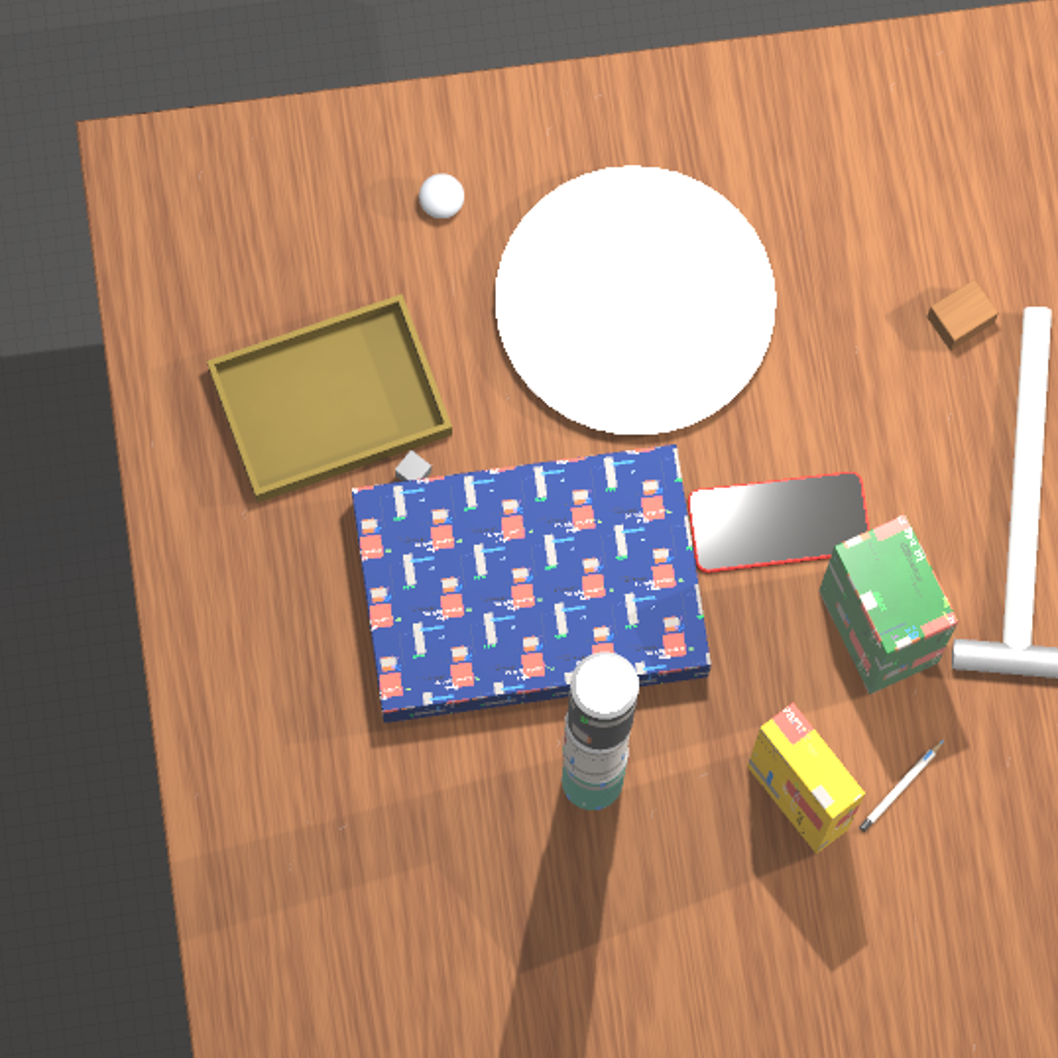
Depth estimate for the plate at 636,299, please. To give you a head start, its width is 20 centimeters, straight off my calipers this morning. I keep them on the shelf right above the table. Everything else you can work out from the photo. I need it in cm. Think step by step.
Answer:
Real size = 20.0 cm (given)
Edges: (496, 299), (773, 299)
Apparent size = 773 - 496 = 277 px
Focal length ≈ 4390 px
Depth = focal length · real size / apparent size = 4390 · 20.0 / 277 = 317.0 cm
